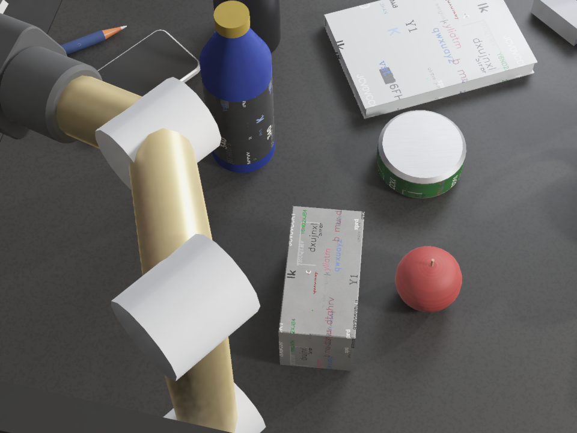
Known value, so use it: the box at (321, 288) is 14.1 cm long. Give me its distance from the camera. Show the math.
Physical span ≈ 14.1 cm (your figure)
Opposite edges: (314, 367), (328, 208)
Span in pixels = √((328 − 314)² + (367 − 208)²) = 160 px
Focal length ≈ 1060 px
Distance = focal length × physical span ÷ span in pixels = 1060 × 14.1 ÷ 160 = 93.4 cm
